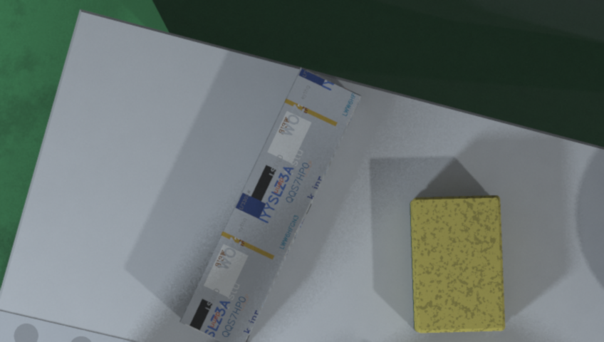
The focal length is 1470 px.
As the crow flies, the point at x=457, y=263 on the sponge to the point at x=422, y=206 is 4.6cm.
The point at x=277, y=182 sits 99.9cm from the camera.
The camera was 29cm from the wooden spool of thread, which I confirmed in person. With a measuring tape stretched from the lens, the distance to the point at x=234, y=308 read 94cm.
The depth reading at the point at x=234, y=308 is 94cm.
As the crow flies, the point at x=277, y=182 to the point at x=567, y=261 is 20.3cm.
